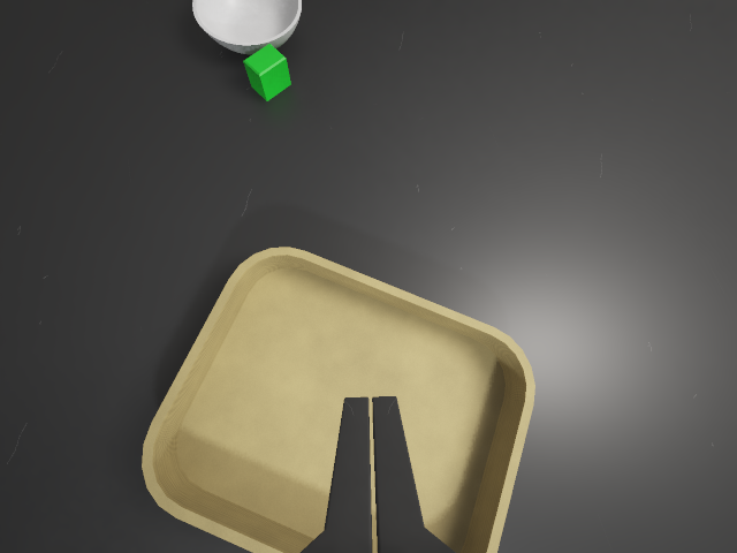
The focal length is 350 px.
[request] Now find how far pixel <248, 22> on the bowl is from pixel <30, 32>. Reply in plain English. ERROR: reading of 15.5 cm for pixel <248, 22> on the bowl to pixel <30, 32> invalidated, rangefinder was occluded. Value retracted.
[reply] The vector from pixel <248, 22> on the bowl to pixel <30, 32> has a length of 19.6 cm.
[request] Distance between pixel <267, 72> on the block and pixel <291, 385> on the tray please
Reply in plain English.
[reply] The segment joining pixel <267, 72> on the block and pixel <291, 385> on the tray has a length of 25.2 cm.
